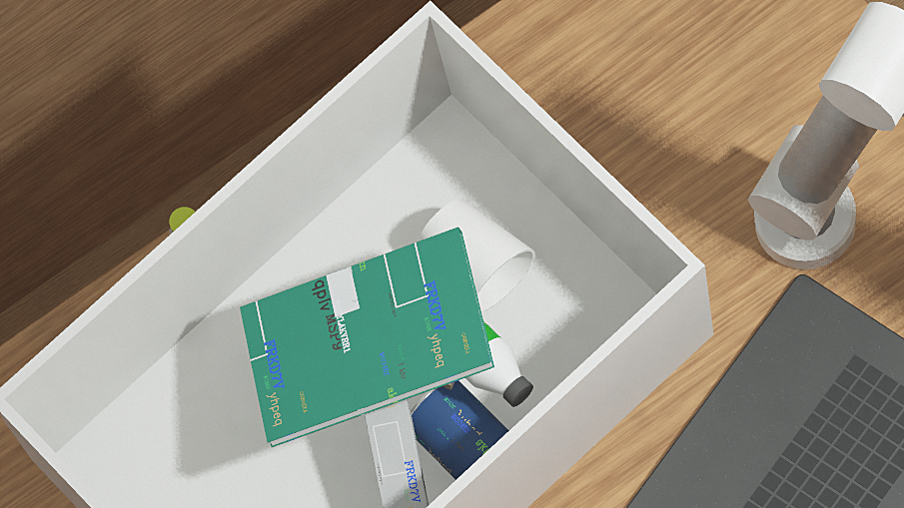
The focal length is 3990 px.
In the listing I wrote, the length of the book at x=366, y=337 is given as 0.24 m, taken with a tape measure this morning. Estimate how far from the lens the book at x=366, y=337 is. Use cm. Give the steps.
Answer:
Physical size = 24.0 cm (given)
Edge pixels: (254, 377), (476, 296)
Size in the image = sqrt((476 - 254)^2 + (377 - 296)^2) = 236 px
Depth = focal length * physical size / size in the image = 3990 * 24.0 / 236 = 405.8 cm
